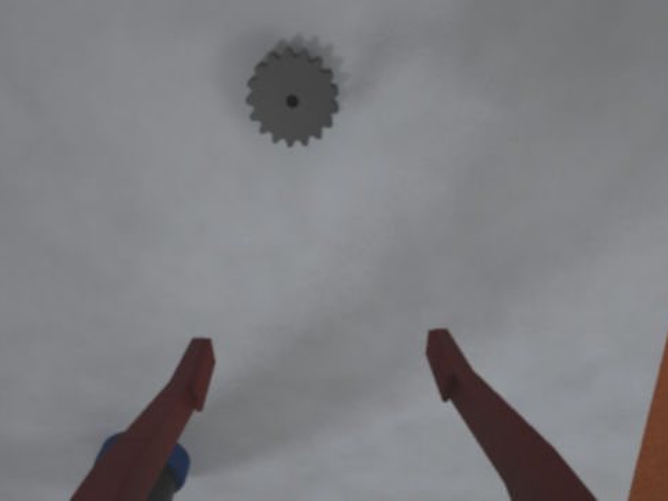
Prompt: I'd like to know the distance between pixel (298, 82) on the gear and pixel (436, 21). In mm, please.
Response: 82

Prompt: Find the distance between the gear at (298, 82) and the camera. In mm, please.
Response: 221

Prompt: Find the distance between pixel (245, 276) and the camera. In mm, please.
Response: 305

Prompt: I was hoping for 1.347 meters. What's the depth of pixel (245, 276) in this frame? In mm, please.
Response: 305

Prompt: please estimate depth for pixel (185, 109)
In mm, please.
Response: 243

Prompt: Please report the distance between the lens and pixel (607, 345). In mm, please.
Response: 351

